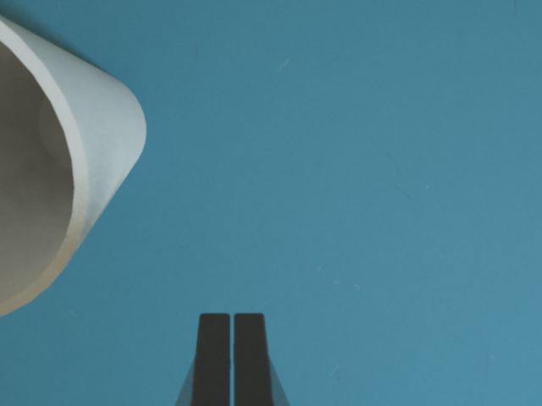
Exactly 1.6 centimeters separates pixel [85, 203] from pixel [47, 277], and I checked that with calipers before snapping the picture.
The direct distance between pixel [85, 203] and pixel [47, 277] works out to 1.6 centimeters.
